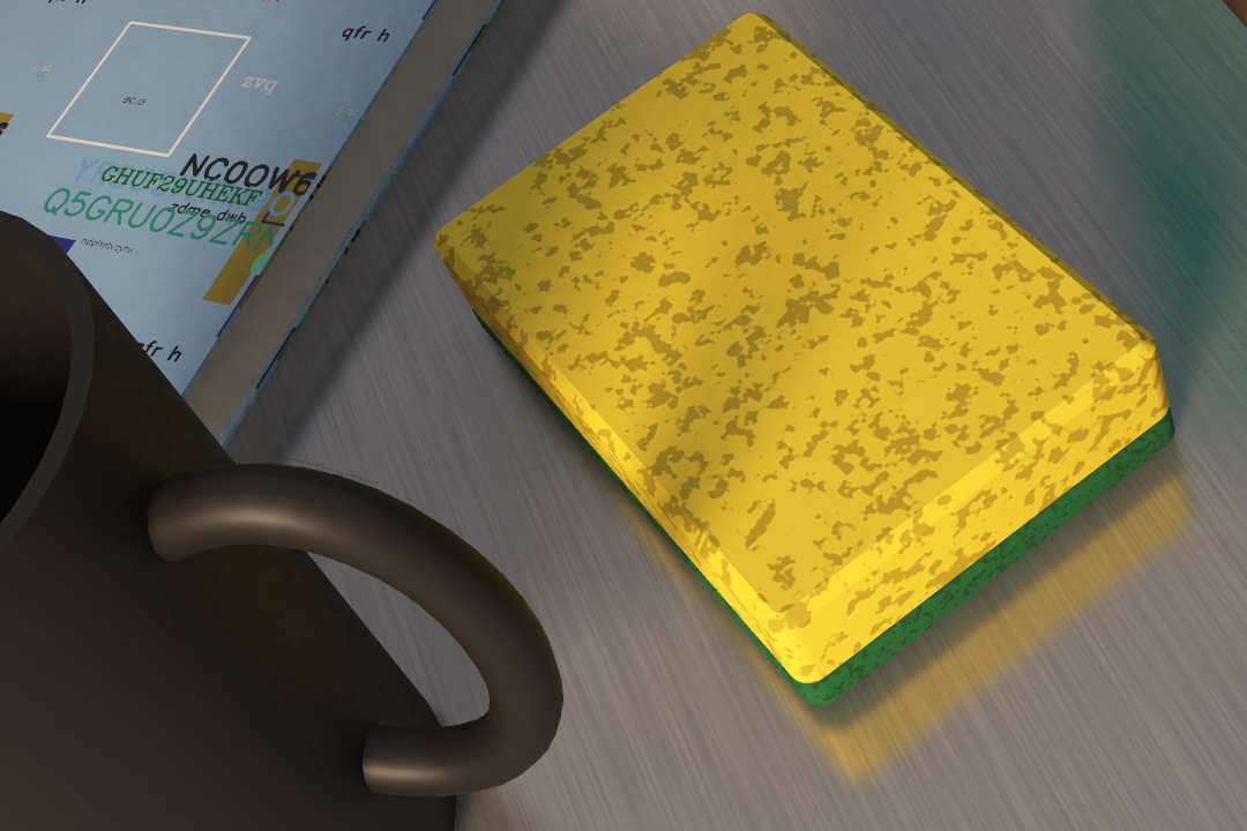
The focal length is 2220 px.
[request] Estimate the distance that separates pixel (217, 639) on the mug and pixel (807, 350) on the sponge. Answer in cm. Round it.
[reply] 11
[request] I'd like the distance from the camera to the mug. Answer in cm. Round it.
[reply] 28
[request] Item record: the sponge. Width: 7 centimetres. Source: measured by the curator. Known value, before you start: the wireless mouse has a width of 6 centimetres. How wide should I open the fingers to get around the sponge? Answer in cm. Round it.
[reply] 7
